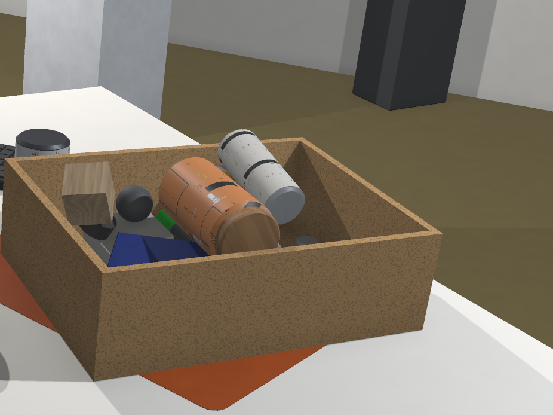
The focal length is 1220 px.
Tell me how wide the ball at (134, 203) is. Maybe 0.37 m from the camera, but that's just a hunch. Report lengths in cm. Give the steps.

Depth ≈ 138.8 cm
Opposite edges: (116, 203), (152, 203)
Apparent span = 152 - 116 = 36 px
Actual span = depth · apparent span / focal length = 138.8 · 36 / 1220 = 4.1 cm
